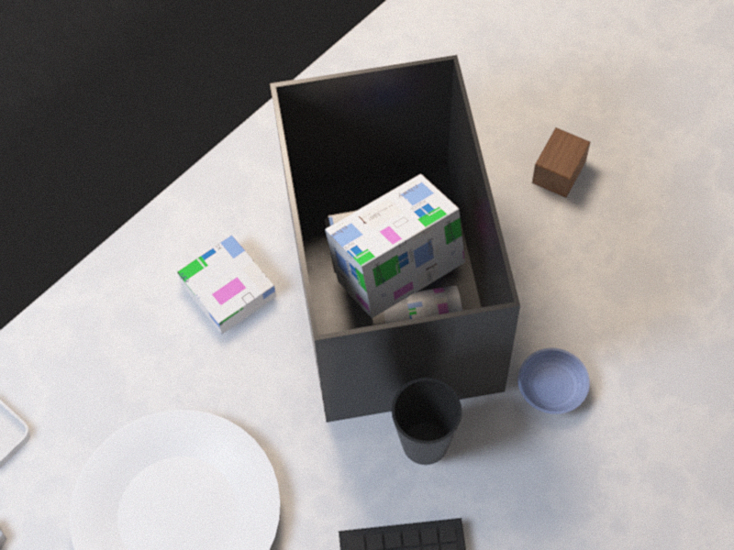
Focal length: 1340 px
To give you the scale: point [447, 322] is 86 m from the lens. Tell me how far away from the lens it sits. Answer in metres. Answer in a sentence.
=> 86 m can't be right. It looks like about 1.29 m.
